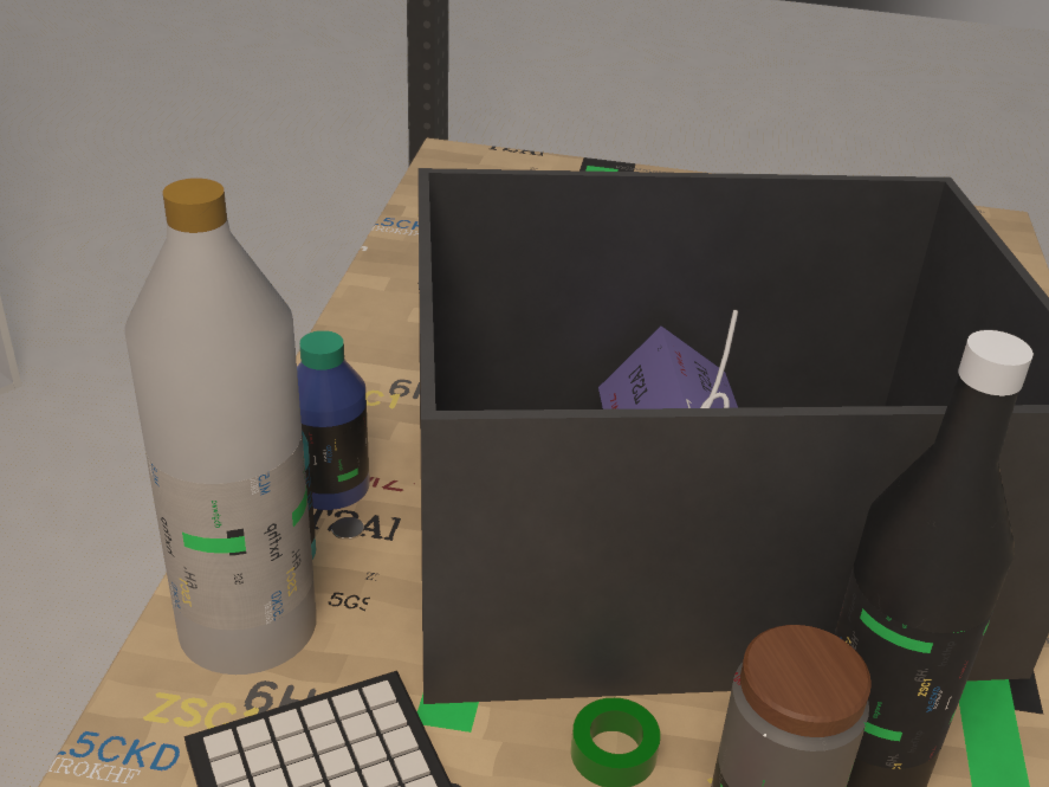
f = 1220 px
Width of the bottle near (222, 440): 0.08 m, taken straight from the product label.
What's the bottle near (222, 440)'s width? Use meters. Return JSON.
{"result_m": 0.08}
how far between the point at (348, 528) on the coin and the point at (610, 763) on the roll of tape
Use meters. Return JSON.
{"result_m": 0.263}
